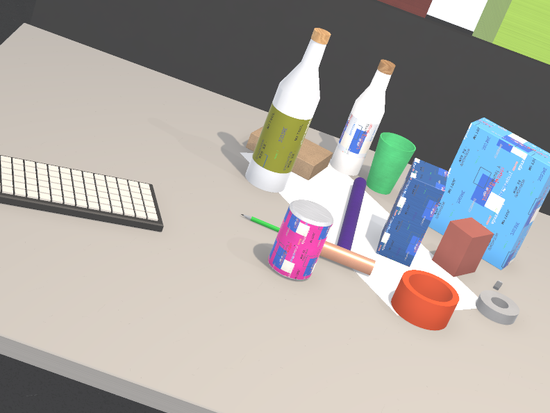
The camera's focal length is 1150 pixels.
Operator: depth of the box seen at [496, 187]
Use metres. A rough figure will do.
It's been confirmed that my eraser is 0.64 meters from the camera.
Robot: Measured from the camera, the box seen at [496, 187] is 2.1 meters away.
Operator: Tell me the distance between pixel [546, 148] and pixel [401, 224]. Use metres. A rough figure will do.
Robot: Pixel [546, 148] and pixel [401, 224] are 0.7 meters apart.
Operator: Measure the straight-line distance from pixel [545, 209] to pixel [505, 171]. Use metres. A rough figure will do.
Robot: The segment joining pixel [545, 209] and pixel [505, 171] has a length of 0.5 meters.
